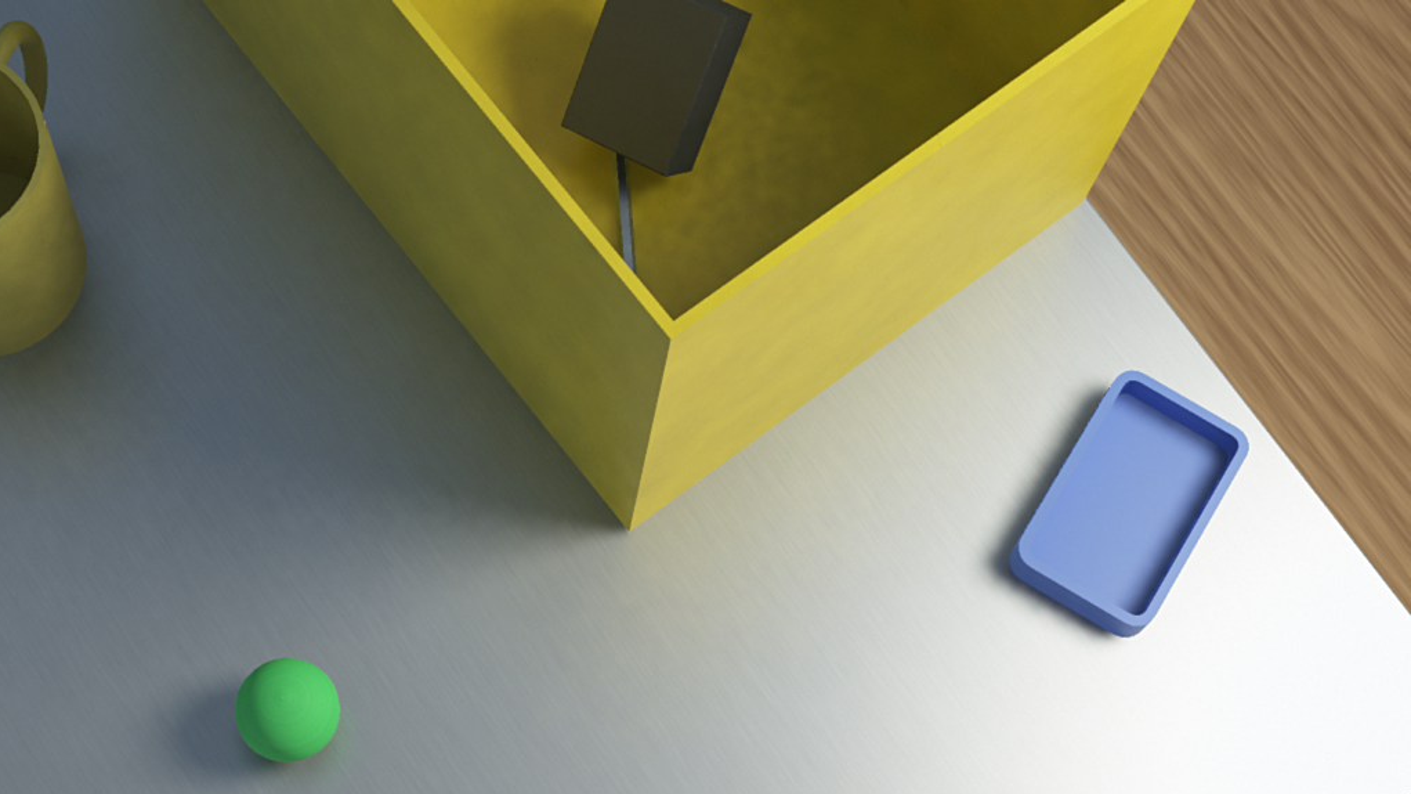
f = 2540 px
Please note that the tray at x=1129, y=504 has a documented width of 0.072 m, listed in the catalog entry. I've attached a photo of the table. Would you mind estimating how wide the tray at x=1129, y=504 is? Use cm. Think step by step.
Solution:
Real span ≈ 7.2 cm (your figure)
There's nothing to calculate: the width is 7.2 cm.
